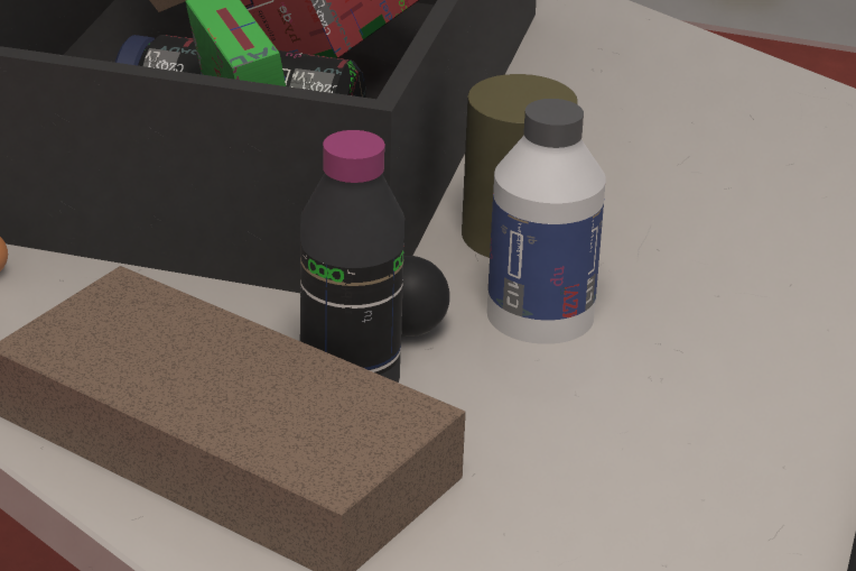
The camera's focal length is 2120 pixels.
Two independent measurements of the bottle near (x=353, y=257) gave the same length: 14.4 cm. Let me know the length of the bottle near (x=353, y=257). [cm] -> 14.4 cm
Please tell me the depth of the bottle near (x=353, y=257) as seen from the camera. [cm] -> 126.1 cm
